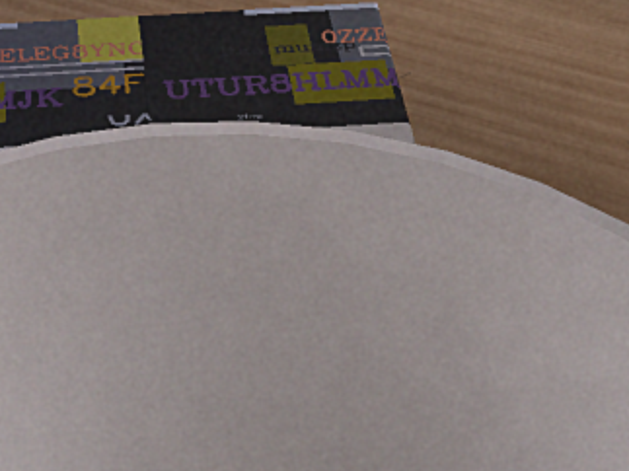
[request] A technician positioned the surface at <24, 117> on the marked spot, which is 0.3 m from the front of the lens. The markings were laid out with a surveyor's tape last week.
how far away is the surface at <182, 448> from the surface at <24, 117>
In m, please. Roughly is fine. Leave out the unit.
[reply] 0.06
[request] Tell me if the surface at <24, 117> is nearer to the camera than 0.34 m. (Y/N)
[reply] Y
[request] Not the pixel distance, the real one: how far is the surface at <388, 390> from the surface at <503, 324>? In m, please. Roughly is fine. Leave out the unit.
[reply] 0.02
